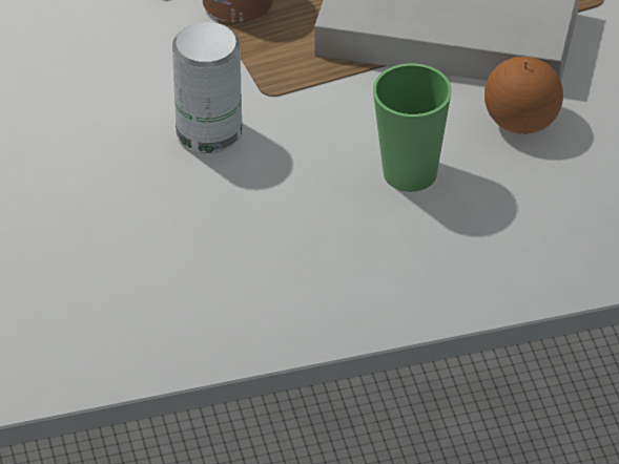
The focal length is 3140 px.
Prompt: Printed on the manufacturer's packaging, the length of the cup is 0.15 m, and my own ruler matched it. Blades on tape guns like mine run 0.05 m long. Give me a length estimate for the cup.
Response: 0.15 m end to end.

